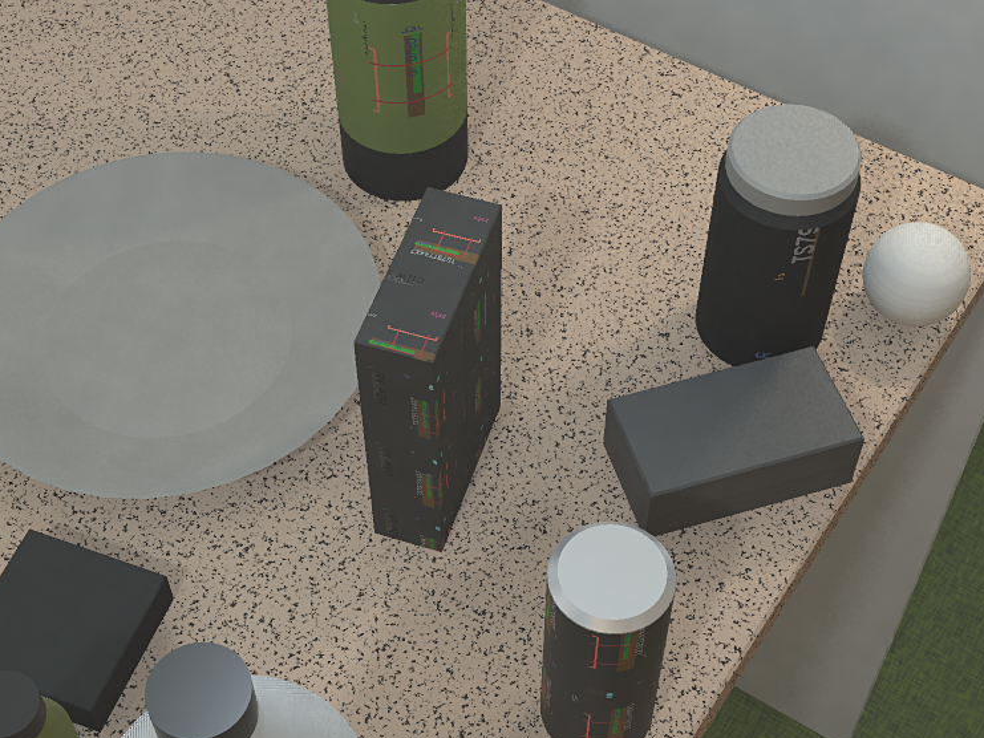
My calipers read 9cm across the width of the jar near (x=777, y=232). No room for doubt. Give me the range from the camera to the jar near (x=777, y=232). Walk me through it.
Real size = 9.0 cm (from the question)
Endpoints: (710, 226), (844, 248)
Size in the image = √((844 - 710)² + (248 - 226)²) = 136 px
Focal length ≈ 1670 px
Distance = focal length × real size / size in the image = 1670 × 9.0 / 136 = 110.5 cm
